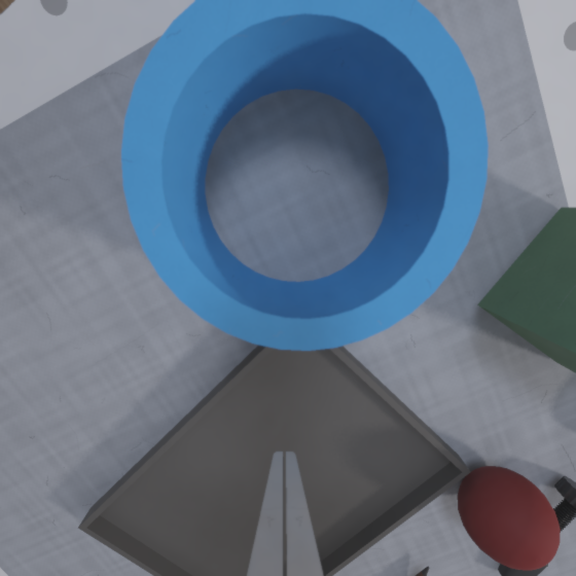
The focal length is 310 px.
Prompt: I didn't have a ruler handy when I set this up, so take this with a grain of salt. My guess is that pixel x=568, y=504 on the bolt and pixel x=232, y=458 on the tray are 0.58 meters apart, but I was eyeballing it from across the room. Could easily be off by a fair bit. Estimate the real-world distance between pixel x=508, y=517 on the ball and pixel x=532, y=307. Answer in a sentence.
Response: It comes to 0.093 meters.

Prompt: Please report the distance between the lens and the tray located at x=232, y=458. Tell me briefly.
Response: 0.158 meters.

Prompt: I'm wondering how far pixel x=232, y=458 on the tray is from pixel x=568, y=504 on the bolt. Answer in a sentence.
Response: They're about 0.174 meters apart.

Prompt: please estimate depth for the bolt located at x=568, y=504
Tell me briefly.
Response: Depth: 0.16 meters.

